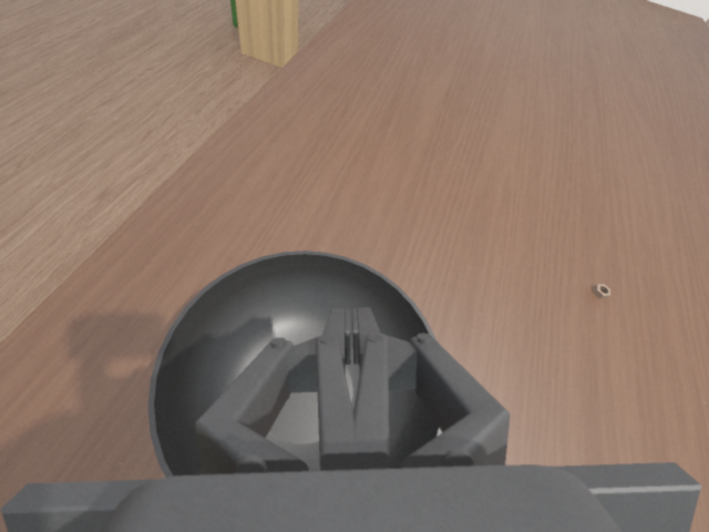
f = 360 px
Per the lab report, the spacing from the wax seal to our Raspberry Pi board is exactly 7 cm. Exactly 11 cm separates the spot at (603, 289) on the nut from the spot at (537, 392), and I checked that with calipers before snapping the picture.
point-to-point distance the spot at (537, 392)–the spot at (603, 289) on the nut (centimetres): 11
